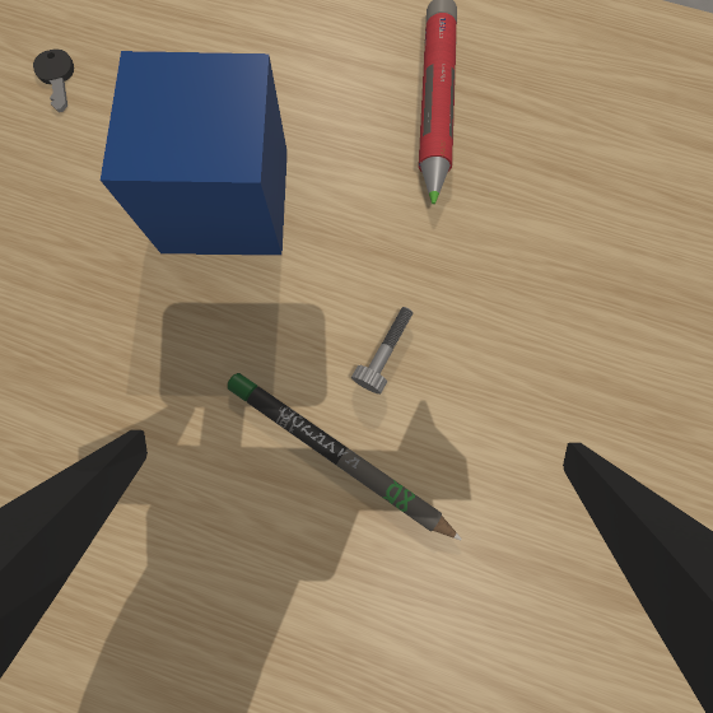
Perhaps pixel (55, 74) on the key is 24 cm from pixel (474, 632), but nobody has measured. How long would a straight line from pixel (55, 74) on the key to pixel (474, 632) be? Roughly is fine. around 33 cm
